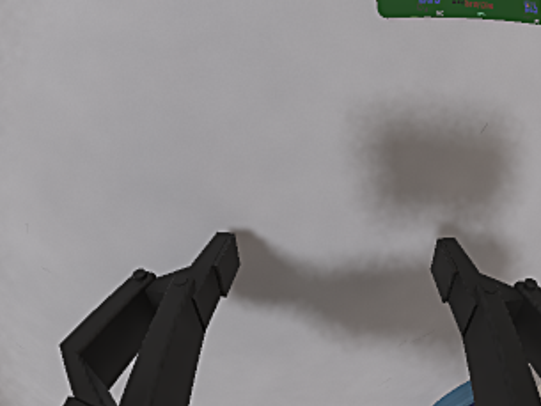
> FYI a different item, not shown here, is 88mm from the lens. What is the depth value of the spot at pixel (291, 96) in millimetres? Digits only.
98
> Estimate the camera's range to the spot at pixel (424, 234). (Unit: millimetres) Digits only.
127
